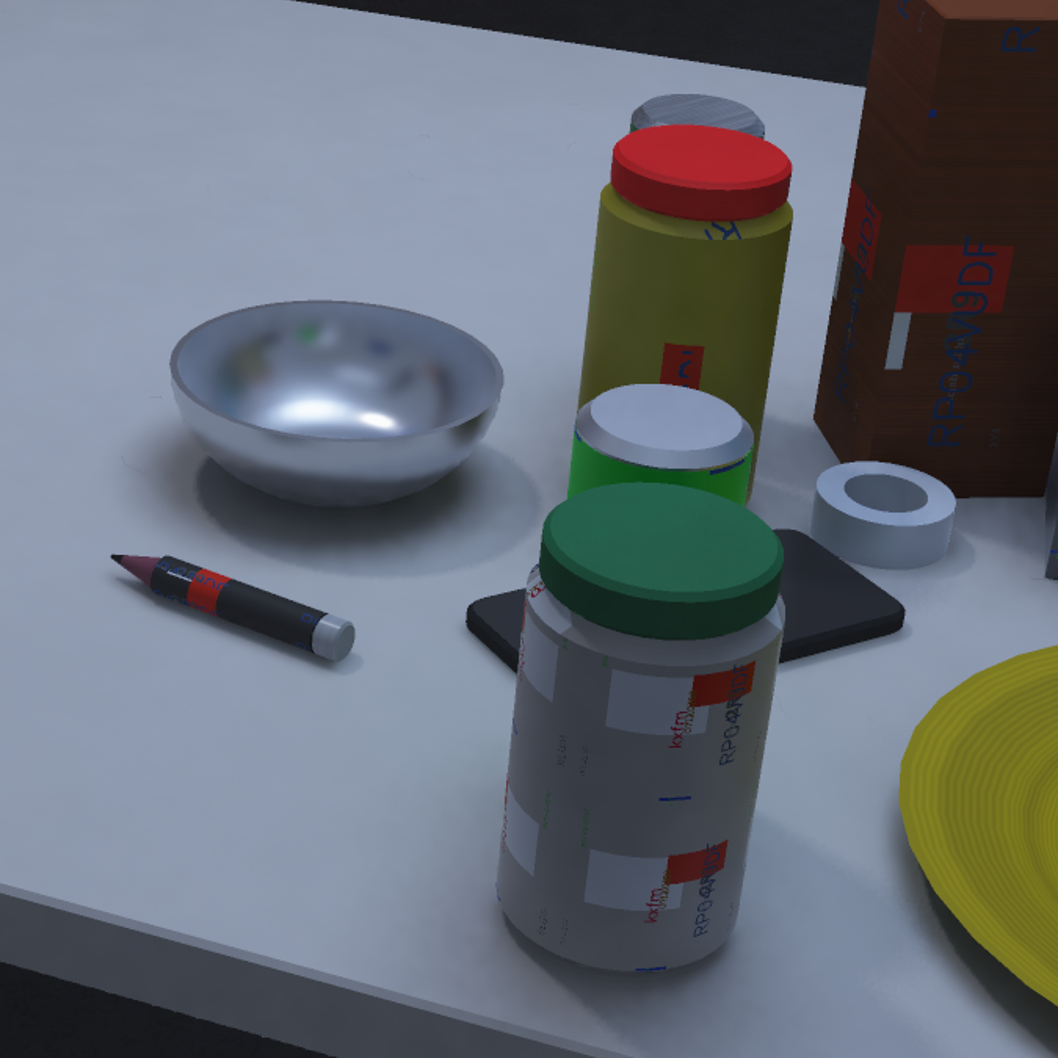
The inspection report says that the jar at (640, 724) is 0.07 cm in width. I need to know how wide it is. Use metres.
It looks closer to 0.07 meters, so I'd double-check that 0.07 cm.
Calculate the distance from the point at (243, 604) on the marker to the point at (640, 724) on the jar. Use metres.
0.231 meters
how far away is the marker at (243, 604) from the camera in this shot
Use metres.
0.856 meters
